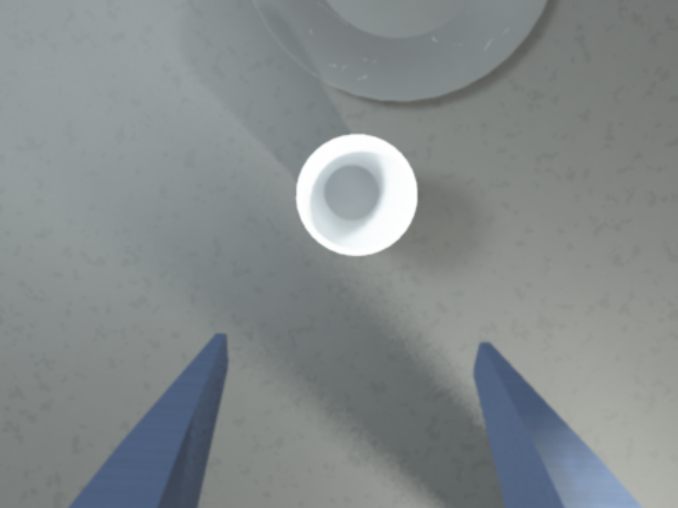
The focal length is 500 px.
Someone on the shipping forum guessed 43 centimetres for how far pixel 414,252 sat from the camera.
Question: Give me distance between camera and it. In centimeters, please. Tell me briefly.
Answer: 41.9 centimetres, roughly.

